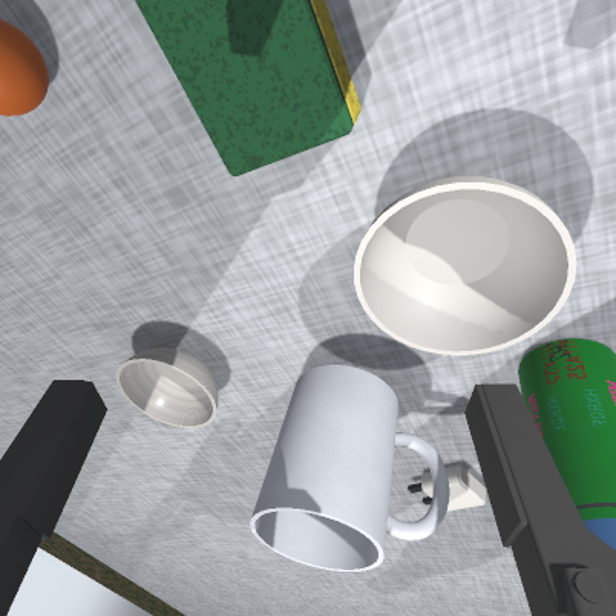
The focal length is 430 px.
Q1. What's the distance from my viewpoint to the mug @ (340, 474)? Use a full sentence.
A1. The mug @ (340, 474) is at a depth of 0.243 meters.

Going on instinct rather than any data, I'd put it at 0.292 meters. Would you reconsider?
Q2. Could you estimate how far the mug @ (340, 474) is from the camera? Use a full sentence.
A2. The camera is separated from the mug @ (340, 474) by 0.243 meters.

